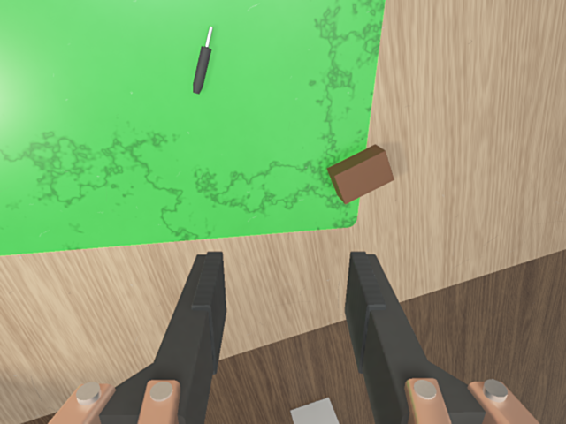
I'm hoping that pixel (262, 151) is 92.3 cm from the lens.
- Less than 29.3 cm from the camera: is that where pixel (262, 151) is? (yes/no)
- no
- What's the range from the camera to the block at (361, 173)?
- approx. 42.8 cm
